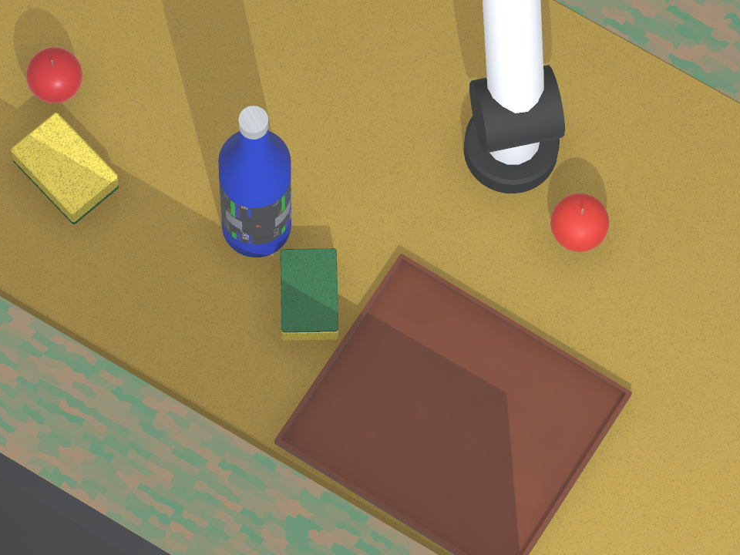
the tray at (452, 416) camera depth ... 3.8 m.
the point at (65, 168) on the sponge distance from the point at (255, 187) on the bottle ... 0.3 m.
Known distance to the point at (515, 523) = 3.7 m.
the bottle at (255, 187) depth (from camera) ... 3.6 m.
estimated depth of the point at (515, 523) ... 3.7 m.
